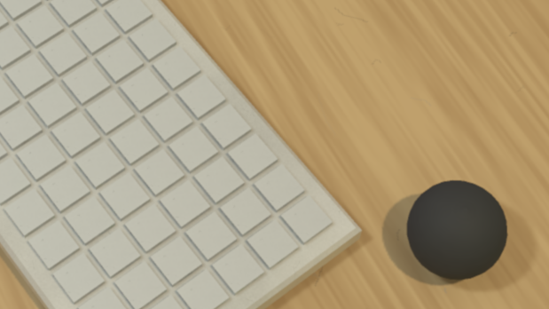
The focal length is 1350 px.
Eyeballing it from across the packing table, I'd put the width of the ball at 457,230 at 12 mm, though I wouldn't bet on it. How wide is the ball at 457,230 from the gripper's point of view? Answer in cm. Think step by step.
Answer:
Distance from the camera ≈ 57.4 cm
Edge pixels: (406, 230), (506, 230)
Size in the image = 506 − 406 = 100 px
True size = distance from the camera × size in the image / focal length = 57.4 × 100 / 1350 = 4.3 cm
